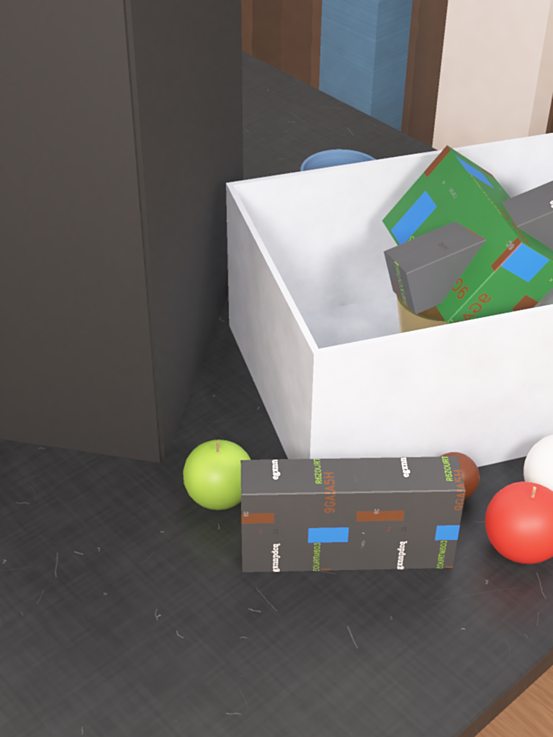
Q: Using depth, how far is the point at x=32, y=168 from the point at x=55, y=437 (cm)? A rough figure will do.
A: About 28 centimeters.
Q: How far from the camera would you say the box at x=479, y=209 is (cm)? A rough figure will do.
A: About 102 centimeters.
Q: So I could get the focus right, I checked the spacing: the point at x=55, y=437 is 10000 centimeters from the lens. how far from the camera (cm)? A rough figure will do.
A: It looks closer to 105 centimeters, so I'd double-check that 10000 centimeters.
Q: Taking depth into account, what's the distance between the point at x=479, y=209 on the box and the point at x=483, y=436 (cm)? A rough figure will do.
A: About 20 centimeters.
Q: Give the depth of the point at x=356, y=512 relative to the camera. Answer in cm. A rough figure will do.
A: About 91 centimeters.
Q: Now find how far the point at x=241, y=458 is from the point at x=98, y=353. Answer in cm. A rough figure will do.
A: About 15 centimeters.
